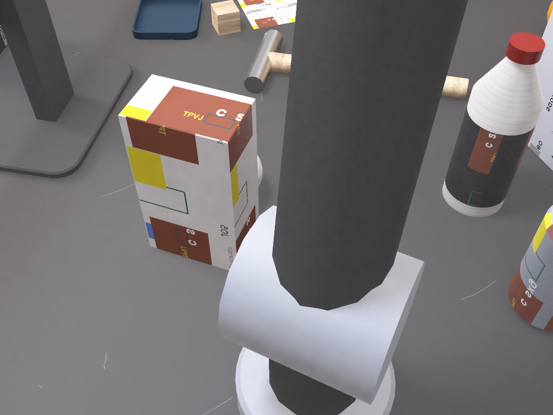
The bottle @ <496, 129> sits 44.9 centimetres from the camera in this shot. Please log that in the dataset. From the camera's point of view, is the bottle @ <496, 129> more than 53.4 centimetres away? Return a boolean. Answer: False
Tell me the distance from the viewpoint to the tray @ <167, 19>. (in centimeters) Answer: Approx. 71.9 centimetres.
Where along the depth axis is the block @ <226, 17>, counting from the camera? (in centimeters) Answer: Approx. 68.7 centimetres.
